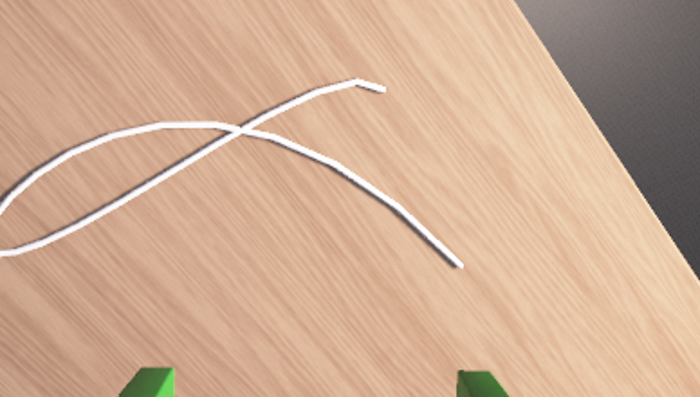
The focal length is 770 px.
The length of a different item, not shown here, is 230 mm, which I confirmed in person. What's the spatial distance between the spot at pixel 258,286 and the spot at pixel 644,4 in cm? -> Approximately 103.9 centimetres
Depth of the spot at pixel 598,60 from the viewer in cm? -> Approximately 122.4 centimetres
